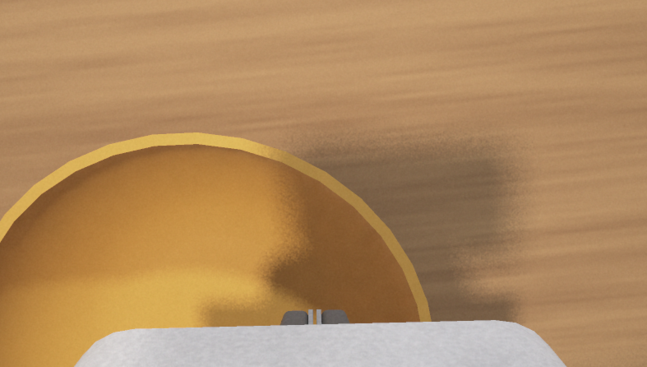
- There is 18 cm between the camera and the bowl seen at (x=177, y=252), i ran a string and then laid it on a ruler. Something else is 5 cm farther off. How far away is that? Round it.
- Going by the figure you gave, it's 23 cm.
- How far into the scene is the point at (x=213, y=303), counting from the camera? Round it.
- Along the camera's viewing axis, the point at (x=213, y=303) is 18 cm out.
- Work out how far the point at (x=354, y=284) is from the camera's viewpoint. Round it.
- Along the camera's viewing axis, the point at (x=354, y=284) is 17 cm out.
